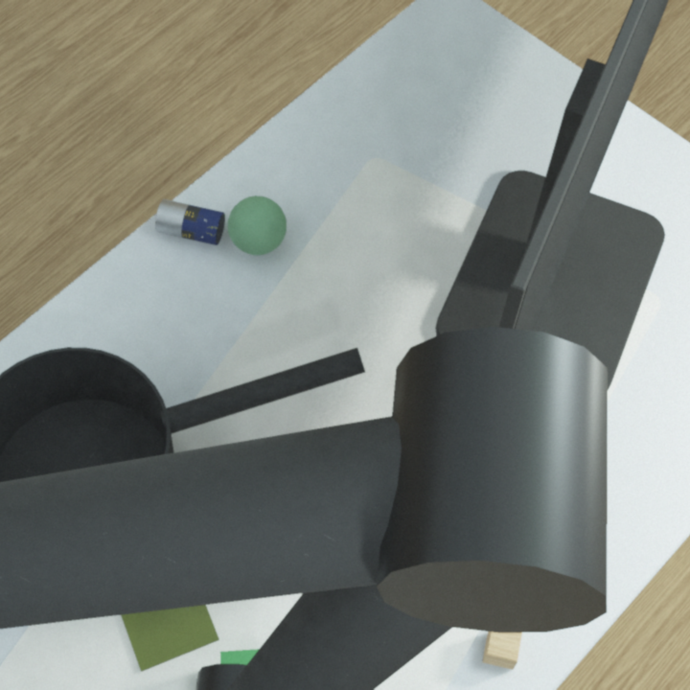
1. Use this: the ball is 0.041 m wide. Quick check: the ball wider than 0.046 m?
No
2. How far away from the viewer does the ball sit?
The depth is 0.897 m.
